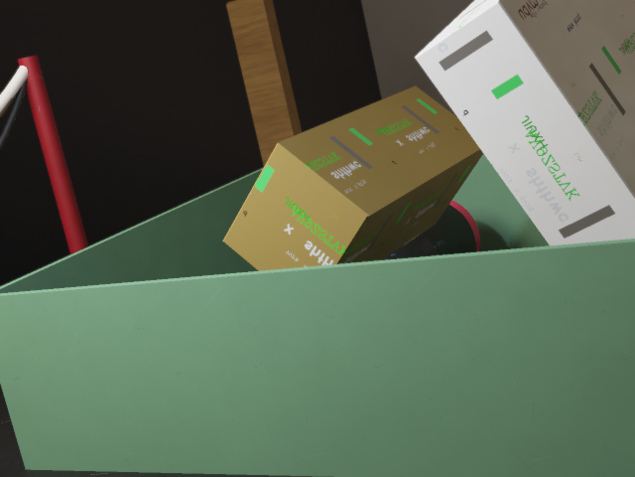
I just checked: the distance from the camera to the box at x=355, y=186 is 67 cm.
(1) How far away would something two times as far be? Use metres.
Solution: 1.34 m
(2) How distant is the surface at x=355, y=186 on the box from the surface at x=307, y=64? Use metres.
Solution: 4.551 m
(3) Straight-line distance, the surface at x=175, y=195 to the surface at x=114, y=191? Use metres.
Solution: 0.283 m
